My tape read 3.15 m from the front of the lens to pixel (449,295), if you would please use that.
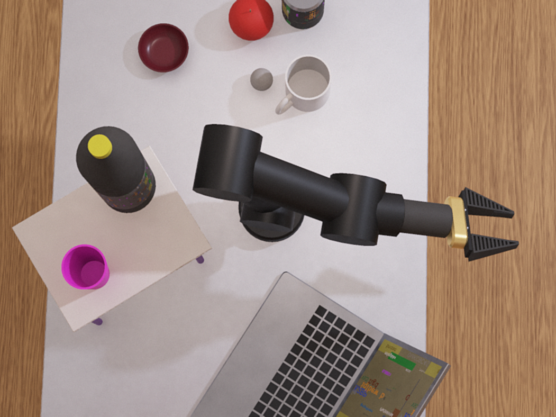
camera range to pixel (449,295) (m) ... 3.15
